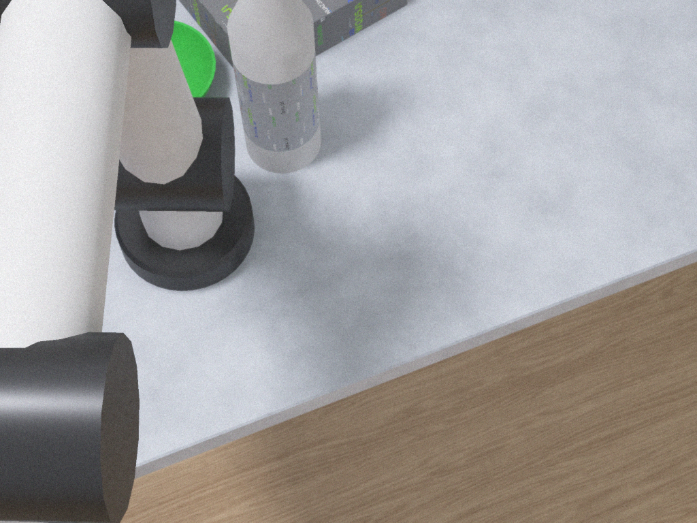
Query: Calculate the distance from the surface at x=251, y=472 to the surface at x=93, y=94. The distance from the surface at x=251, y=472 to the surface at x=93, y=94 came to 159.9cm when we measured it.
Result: From what you told me, 159.9cm.
